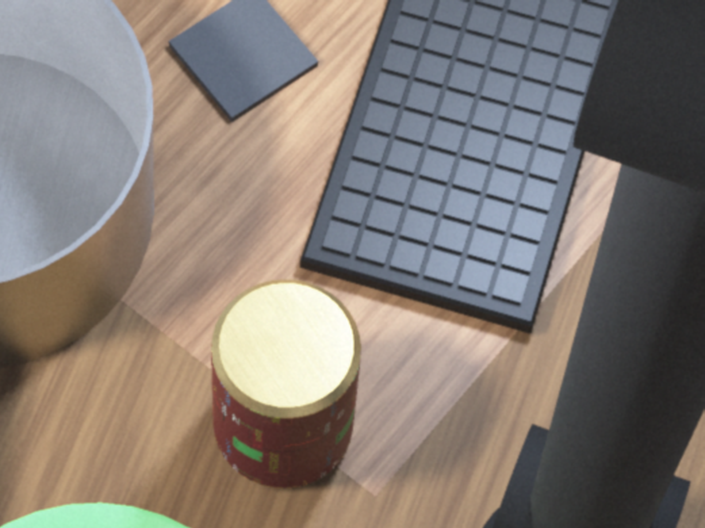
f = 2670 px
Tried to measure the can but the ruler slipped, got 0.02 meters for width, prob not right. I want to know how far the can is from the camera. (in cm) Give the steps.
Physical size ≈ 7.1 cm
Endpoints: (213, 383), (357, 383)
Apparent size = 357 - 213 = 144 px
Distance = focal length * physical size / apparent size = 2670 * 7.1 / 144 = 131.6 cm
